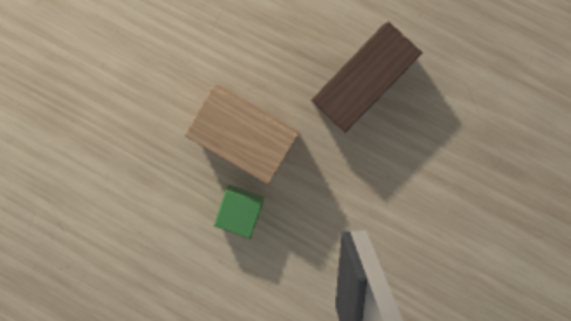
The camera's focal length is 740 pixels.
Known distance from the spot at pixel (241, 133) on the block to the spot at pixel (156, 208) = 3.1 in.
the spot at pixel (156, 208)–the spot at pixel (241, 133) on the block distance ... 3.1 in
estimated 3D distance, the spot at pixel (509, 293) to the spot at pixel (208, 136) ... 7.3 in
